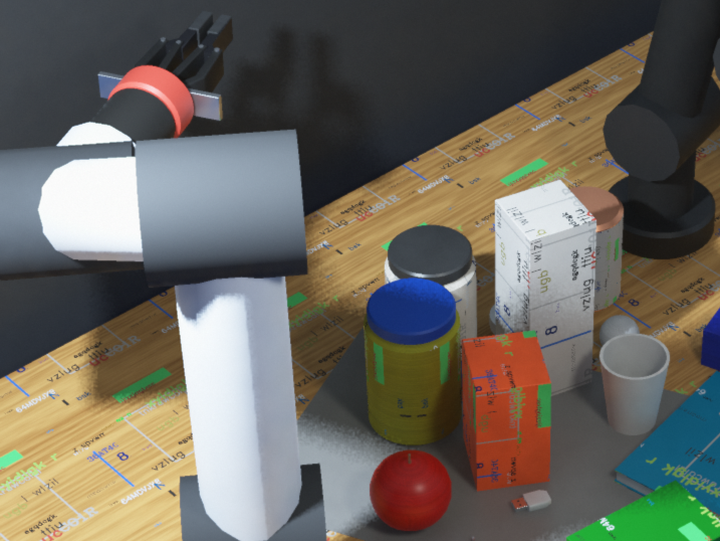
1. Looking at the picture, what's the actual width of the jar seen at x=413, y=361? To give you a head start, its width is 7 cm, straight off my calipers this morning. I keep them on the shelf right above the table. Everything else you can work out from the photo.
7 cm
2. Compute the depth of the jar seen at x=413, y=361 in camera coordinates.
166 cm
